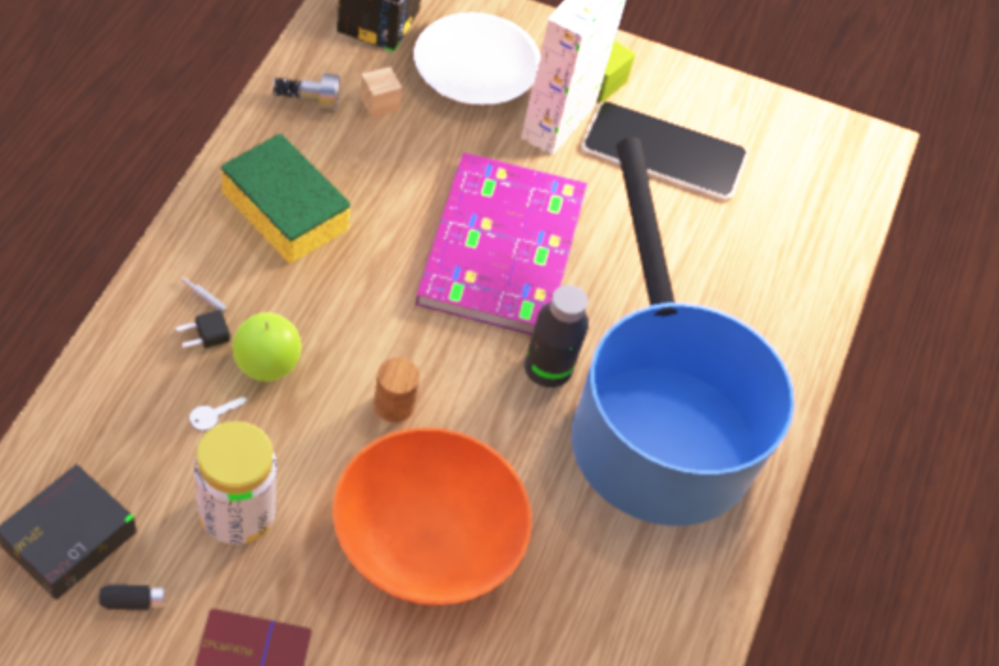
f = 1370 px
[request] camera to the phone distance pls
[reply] Approximately 1386 mm
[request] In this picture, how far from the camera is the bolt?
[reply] Approximately 1383 mm
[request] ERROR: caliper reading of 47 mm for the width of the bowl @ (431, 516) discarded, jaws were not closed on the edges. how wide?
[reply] Approximately 158 mm
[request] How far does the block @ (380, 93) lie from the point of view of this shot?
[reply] Approximately 1378 mm
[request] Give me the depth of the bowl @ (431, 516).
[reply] Approximately 1172 mm
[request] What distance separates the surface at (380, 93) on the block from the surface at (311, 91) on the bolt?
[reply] Approximately 70 mm
